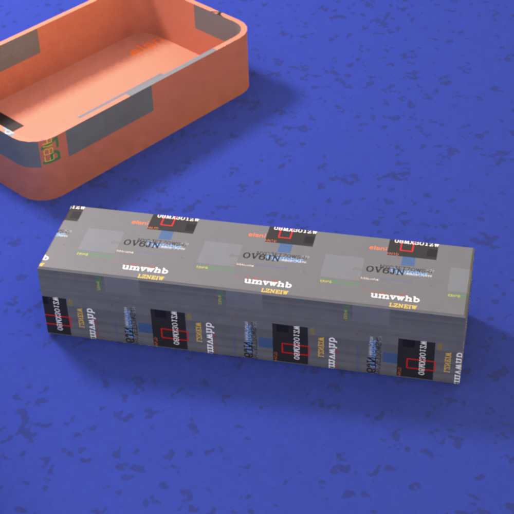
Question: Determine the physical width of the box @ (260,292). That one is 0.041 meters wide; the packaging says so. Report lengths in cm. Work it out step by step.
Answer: Physical size ≈ 4.1 cm (as stated)
So the width is 4.1 cm.
